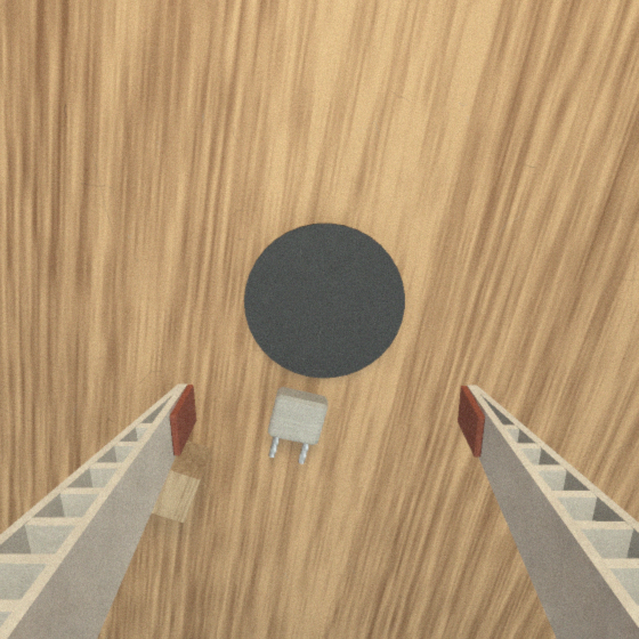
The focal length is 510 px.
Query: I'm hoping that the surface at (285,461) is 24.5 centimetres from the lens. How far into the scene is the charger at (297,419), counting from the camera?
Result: The charger at (297,419) sits about 30.4 centimetres away.
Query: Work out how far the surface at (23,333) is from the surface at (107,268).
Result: Straight line: 6.7 centimetres.
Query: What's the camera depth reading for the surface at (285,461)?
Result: Approximately 33.1 centimetres.
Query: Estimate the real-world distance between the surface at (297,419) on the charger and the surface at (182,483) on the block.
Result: Just about 7.6 centimetres.
